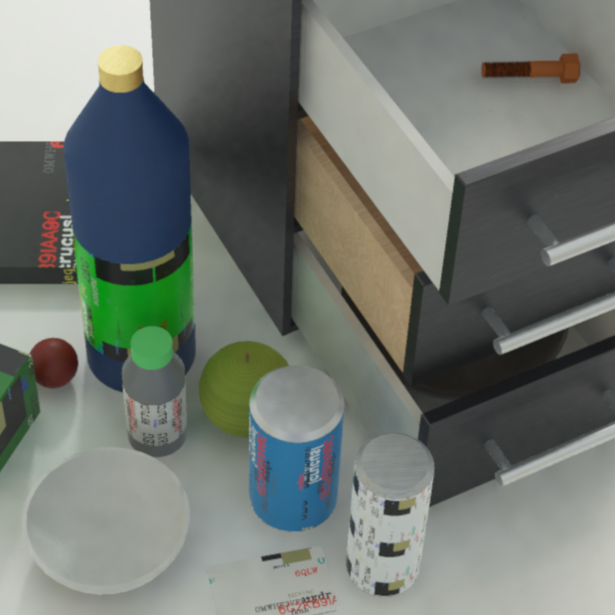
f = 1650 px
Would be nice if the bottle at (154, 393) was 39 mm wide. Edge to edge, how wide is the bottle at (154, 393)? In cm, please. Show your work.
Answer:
Depth ≈ 121.1 cm
Opposite edges: (124, 392), (185, 390)
Apparent span = sqrt((185 - 124)^2 + (392 - 390)^2) = 61 px
Physical span = depth * apparent span / focal length = 121.1 * 61 / 1650 = 4.5 cm
